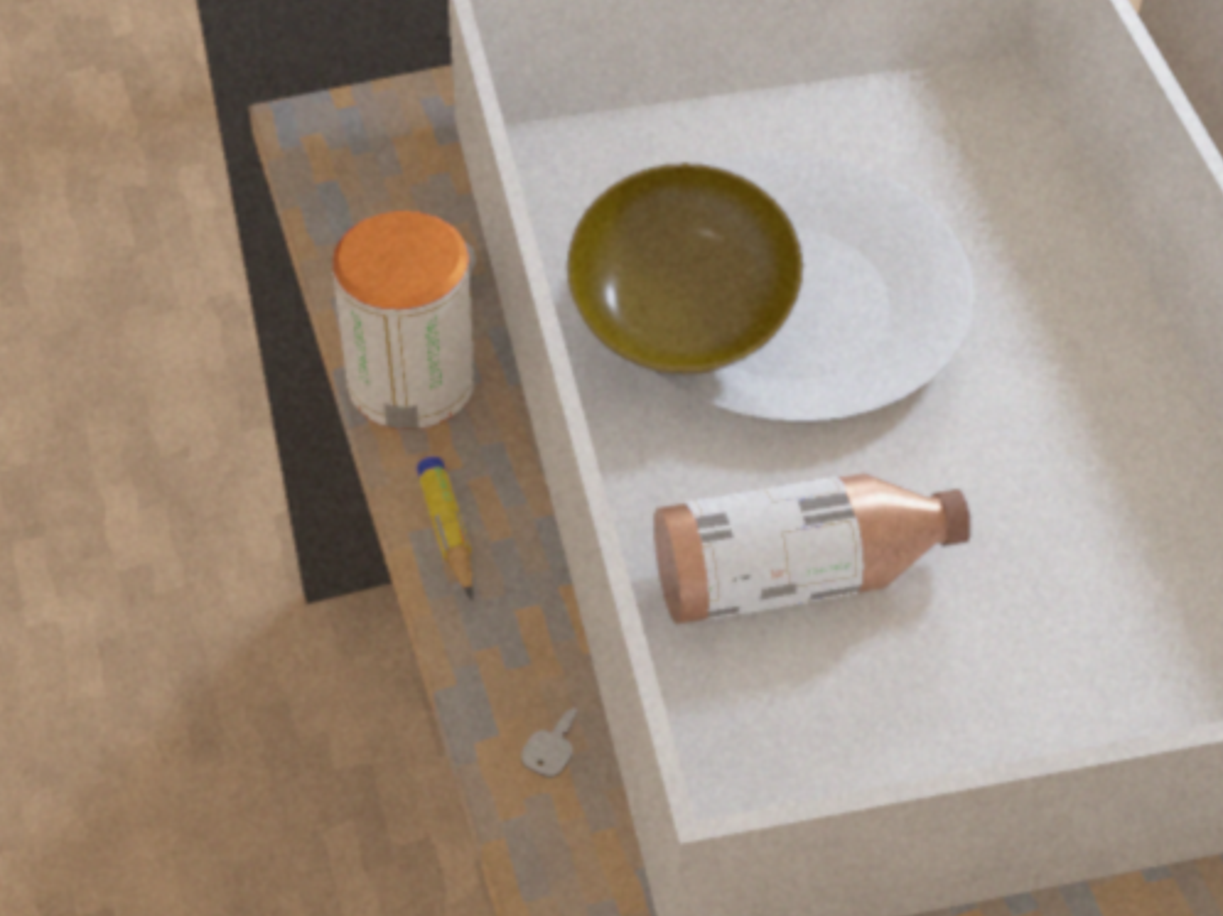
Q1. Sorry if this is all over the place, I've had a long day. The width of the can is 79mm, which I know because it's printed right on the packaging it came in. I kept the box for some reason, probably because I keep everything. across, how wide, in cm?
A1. 7.9

